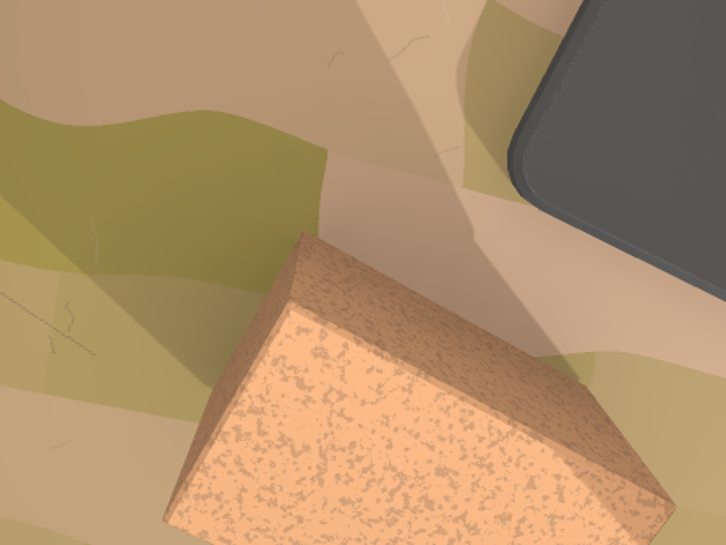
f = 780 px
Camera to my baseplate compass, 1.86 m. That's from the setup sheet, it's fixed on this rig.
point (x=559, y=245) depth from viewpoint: 0.15 m
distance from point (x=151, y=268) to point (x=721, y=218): 0.11 m
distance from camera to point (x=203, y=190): 0.14 m
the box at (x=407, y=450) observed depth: 0.11 m
